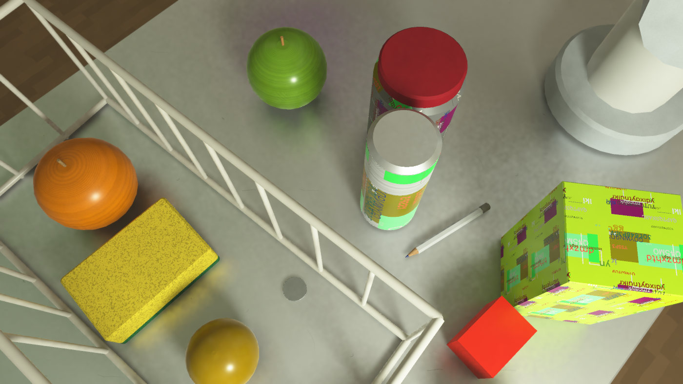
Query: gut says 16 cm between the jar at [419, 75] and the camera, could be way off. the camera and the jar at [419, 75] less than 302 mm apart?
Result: No.
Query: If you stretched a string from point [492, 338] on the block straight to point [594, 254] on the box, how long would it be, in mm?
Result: 111 mm.
